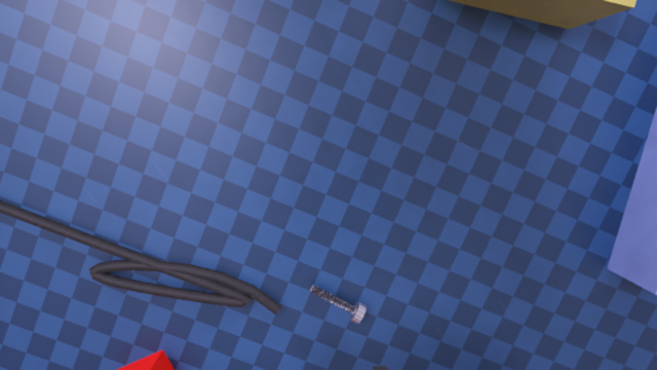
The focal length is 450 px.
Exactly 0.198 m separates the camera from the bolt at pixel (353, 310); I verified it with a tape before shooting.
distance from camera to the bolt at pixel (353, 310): 0.198 m
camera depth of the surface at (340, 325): 0.205 m
